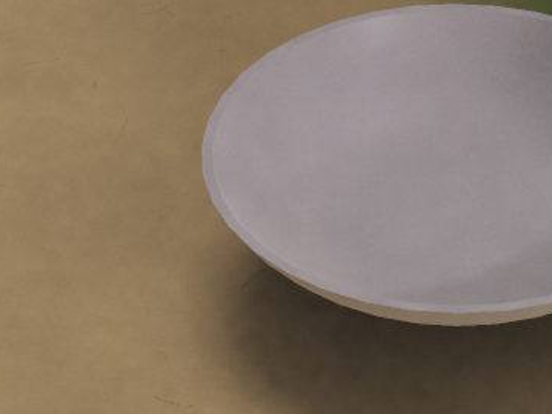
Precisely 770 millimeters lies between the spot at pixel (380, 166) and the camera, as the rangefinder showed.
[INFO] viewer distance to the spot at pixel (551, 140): 773 millimeters
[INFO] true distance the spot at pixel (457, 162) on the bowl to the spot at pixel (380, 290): 54 millimeters
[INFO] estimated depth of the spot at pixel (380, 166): 770 millimeters
